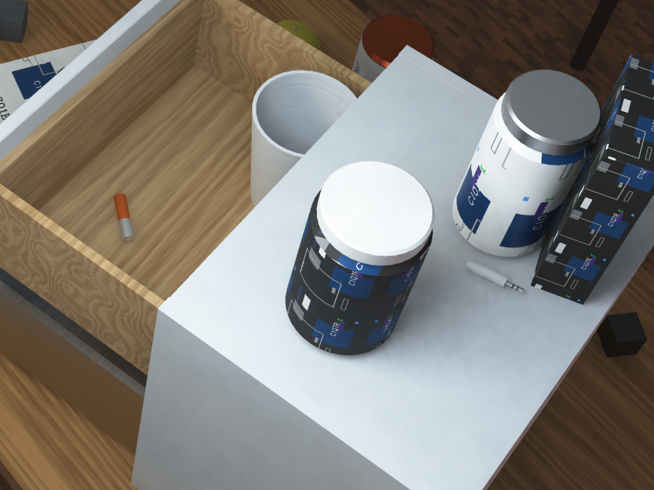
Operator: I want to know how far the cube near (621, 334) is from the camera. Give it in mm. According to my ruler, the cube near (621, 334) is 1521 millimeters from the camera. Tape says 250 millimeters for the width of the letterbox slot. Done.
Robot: 1521 millimeters
